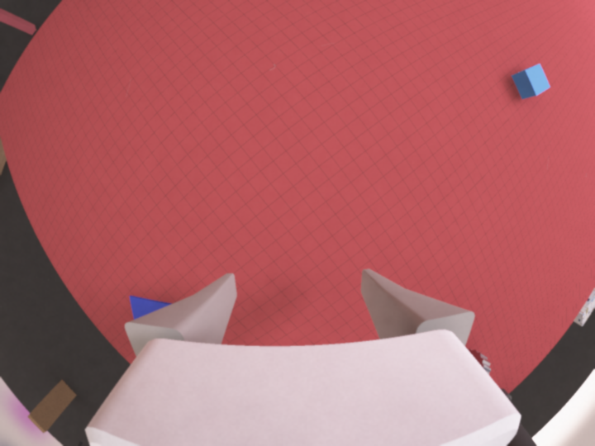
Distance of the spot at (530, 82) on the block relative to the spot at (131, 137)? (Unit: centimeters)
Approximately 36.9 cm.
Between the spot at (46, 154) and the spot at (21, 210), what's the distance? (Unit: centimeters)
Approximately 143.8 cm.
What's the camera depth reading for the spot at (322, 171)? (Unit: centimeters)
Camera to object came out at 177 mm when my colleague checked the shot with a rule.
17.7 cm.
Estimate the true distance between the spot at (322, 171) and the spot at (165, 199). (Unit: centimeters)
Approximately 12.2 cm.
